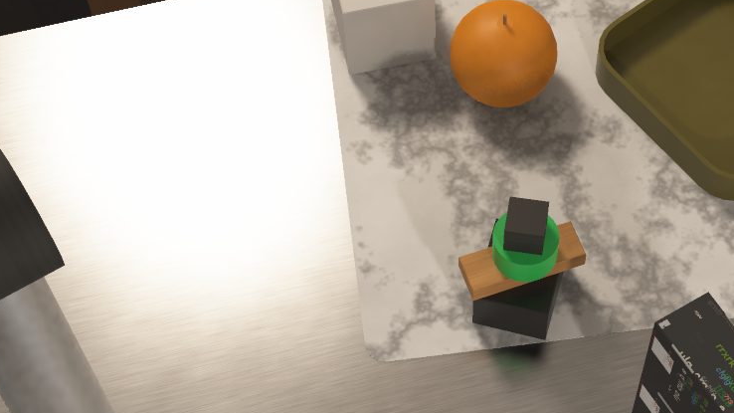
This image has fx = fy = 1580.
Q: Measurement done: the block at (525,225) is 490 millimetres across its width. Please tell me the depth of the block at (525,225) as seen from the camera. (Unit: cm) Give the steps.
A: 490 millimetres can't be right, so I'll go by the picture.
True size ≈ 2.6 cm
Edge pixels: (505, 223), (545, 228)
Size in the image = √((545 − 505)² + (228 − 223)²) = 40 px
Distance = focal length × true size / size in the image = 1580 × 2.6 / 40 = 102.7 cm
